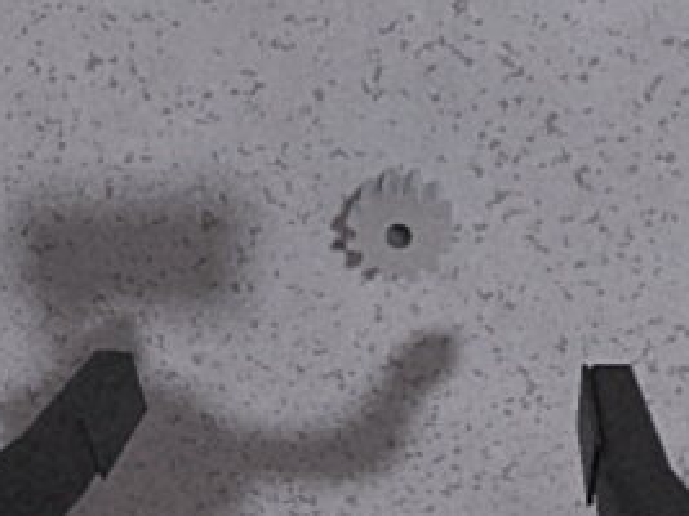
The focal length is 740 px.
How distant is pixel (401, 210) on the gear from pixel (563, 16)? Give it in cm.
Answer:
Roughly 5.5 cm
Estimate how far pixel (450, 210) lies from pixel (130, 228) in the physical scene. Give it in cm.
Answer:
Roughly 8.2 cm
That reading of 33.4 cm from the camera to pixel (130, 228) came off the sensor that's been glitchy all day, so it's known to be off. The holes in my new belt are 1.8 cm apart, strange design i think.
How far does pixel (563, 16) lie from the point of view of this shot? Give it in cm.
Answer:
Roughly 15 cm
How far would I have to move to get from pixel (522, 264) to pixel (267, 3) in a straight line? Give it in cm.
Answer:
Roughly 8.6 cm
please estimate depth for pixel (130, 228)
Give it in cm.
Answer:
Roughly 18.8 cm
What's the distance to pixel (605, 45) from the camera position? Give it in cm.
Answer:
Roughly 15.1 cm
